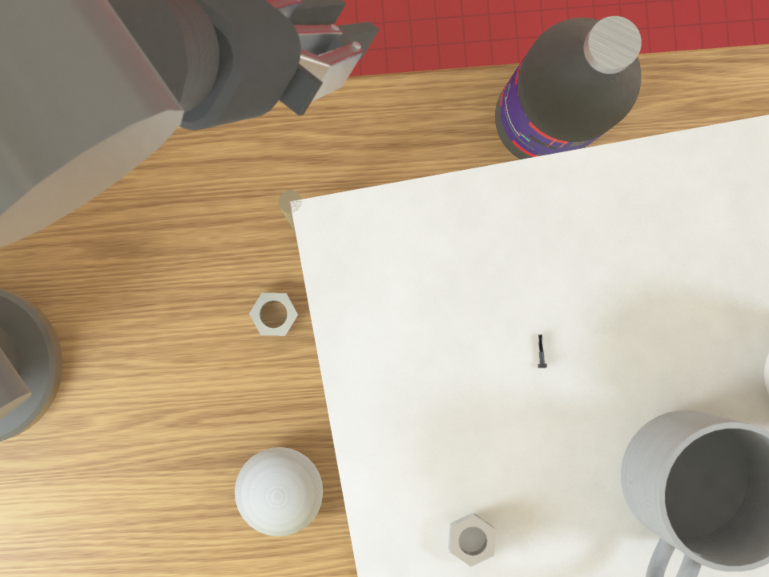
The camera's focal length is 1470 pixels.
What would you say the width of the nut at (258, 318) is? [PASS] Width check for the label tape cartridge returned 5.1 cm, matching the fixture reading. 3.7 cm.
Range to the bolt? 85.9 cm.
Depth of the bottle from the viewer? 90.7 cm.
